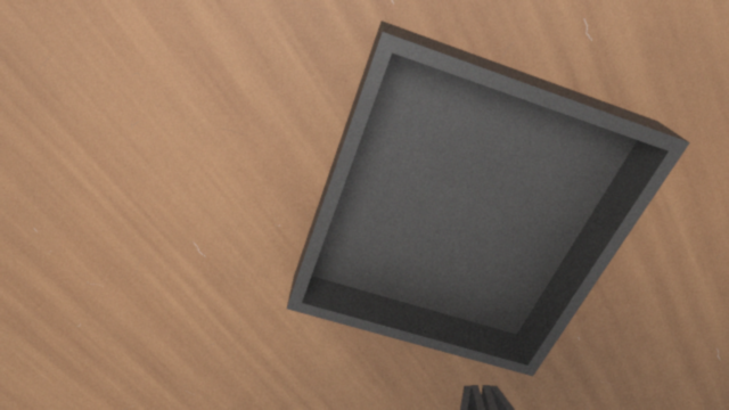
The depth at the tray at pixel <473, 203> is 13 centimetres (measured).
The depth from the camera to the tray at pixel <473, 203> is 13 centimetres.
